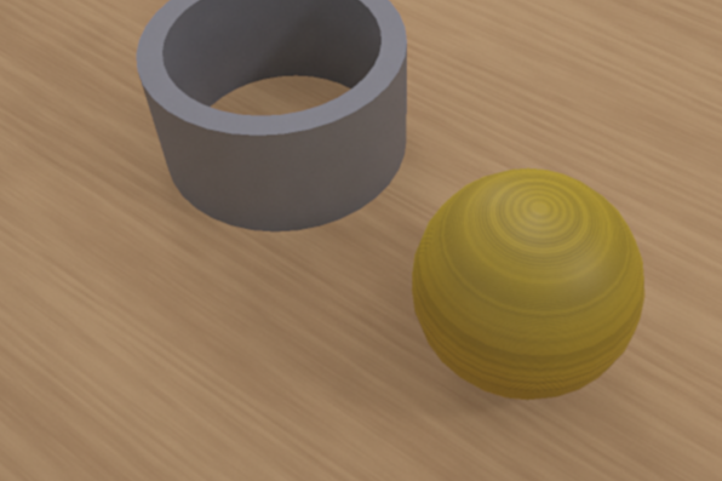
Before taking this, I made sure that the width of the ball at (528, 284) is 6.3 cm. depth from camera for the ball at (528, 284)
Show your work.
True span ~ 6.3 cm (as stated)
Endpoints: (412, 284), (643, 284)
Span in the image = 643 - 412 = 231 px
Focal length ~ 840 px
Depth = focal length * true span / span in the image = 840 * 6.3 / 231 = 22.9 cm
